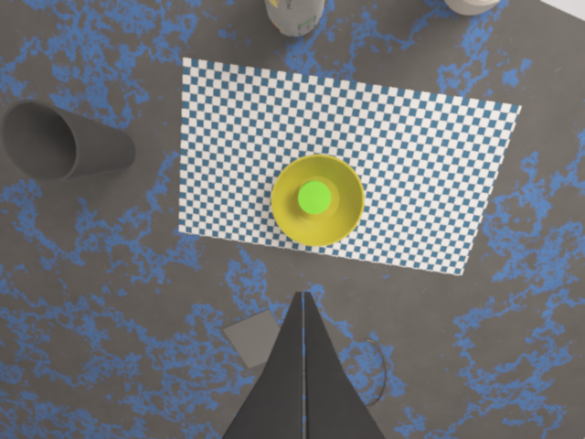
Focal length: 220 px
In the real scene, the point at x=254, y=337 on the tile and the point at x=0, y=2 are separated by 62.2 centimetres, point to point.
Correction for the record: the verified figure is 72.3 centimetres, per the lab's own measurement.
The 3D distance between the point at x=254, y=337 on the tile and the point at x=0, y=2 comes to 72.3 centimetres.
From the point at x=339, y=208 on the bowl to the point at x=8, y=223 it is 65.5 centimetres.
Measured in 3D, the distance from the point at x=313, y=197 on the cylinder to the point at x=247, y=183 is 12.9 centimetres.
